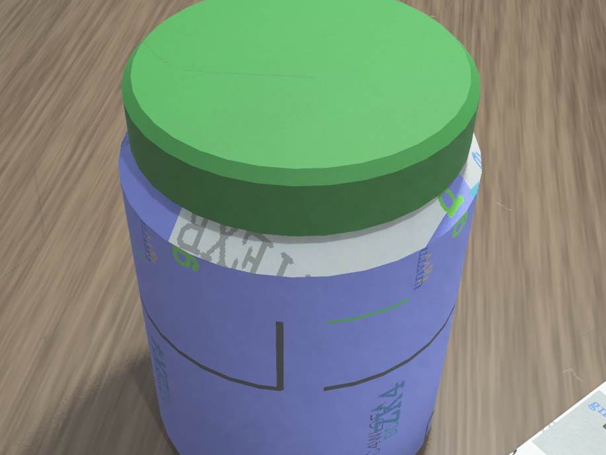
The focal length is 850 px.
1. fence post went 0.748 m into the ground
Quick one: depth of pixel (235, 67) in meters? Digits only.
0.159
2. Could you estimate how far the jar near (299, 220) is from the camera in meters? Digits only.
0.141
